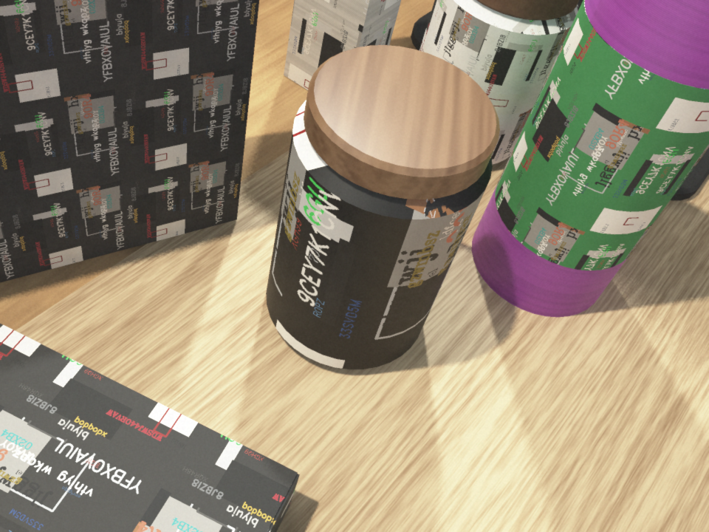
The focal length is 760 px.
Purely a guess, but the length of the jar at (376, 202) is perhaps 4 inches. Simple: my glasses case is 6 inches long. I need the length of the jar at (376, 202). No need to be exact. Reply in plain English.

The true length of the jar at (376, 202), not its pixel size, is 6 inches.

